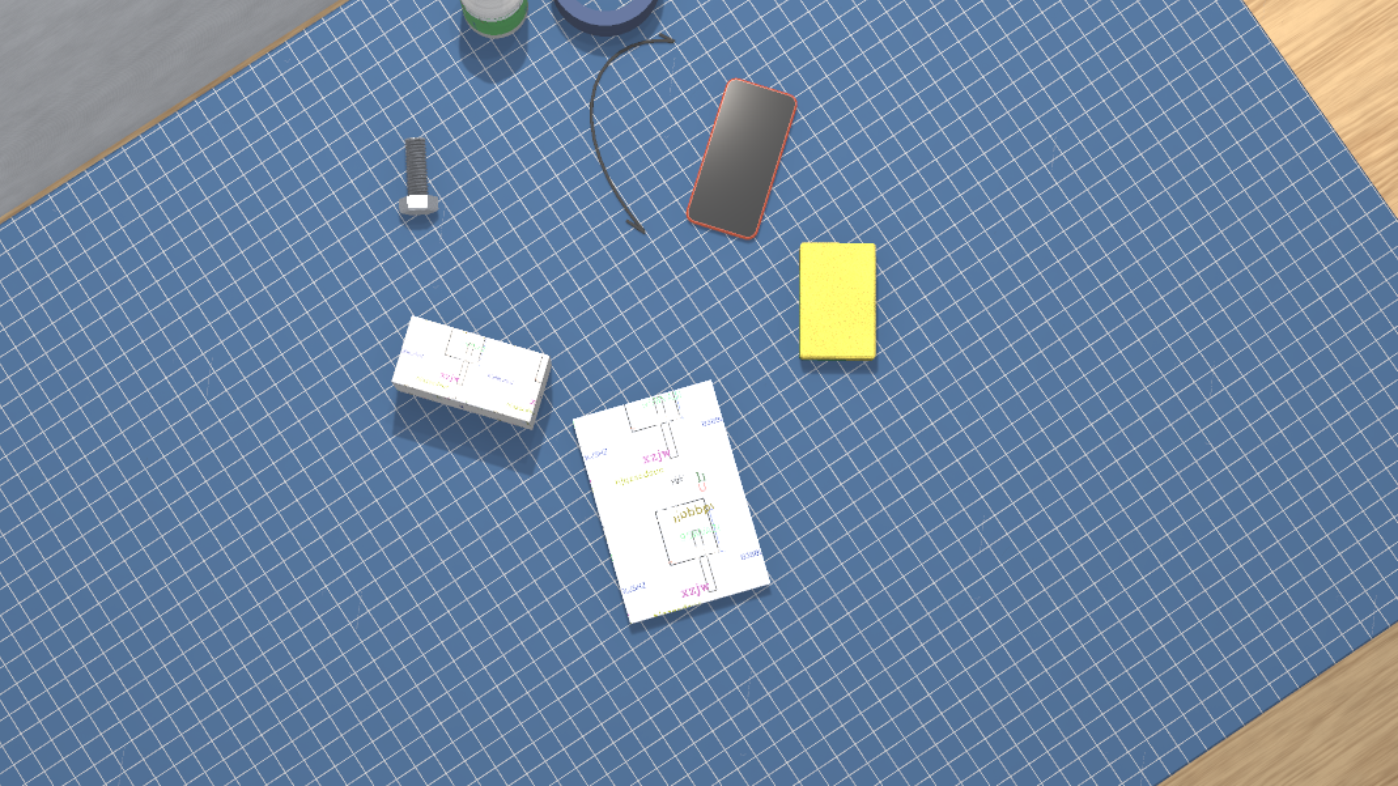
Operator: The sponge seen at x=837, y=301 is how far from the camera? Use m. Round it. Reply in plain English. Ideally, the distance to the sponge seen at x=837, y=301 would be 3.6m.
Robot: Somewhere near 3.2m.
